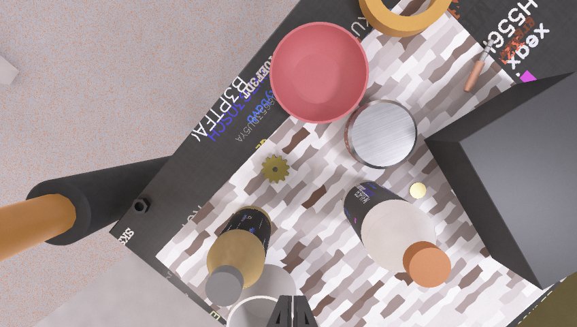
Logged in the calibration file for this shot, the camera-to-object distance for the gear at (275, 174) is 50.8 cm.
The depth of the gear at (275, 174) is 50.8 cm.
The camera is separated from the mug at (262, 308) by 54.2 cm.
